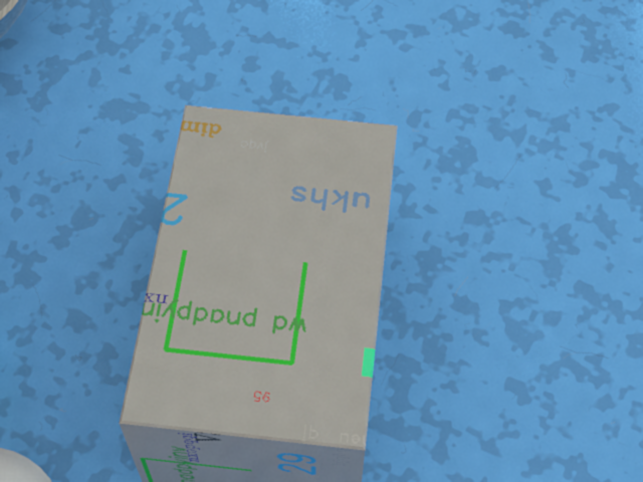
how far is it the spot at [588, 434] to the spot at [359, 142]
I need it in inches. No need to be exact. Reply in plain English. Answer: Going straight from the spot at [588, 434] to the spot at [359, 142] covers 6 in.
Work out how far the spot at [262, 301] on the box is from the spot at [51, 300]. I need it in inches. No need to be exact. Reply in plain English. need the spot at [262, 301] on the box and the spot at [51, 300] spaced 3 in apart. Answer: The 3D distance between the spot at [262, 301] on the box and the spot at [51, 300] comes to 4 in.
